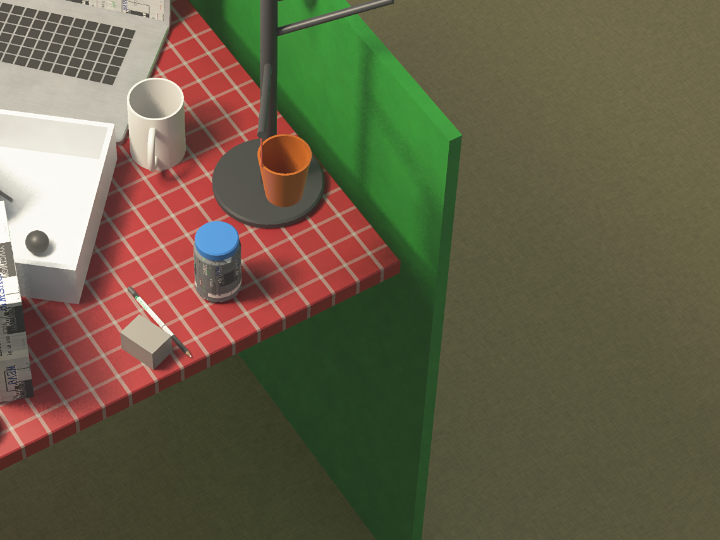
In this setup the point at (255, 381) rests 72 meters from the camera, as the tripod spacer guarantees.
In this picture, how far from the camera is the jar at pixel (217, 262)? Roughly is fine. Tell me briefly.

3.2 meters or so.

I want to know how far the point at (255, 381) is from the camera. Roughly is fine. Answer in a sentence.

It looks closer to 4.3 meters, so I'd double-check that 72 meters.

